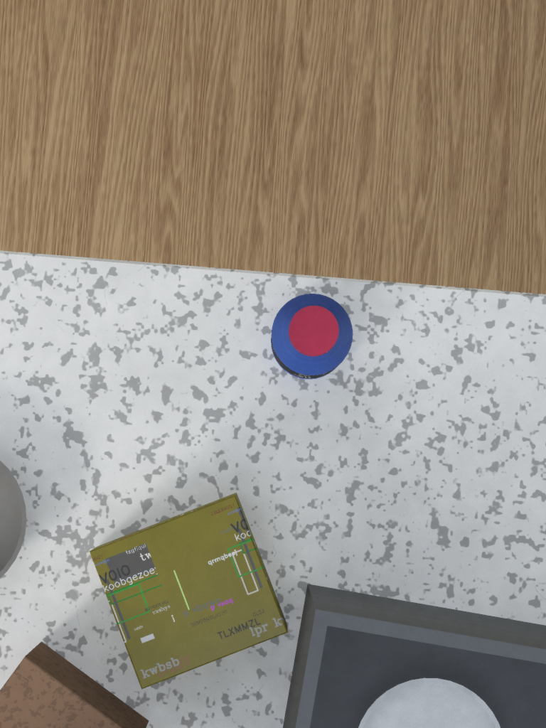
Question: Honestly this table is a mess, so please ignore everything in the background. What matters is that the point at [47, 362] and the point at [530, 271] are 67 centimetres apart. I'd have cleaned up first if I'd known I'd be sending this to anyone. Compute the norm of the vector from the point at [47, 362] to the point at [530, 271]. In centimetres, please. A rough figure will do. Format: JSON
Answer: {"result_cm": 67}

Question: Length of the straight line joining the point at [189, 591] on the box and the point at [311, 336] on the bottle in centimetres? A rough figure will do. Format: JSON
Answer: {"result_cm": 16}

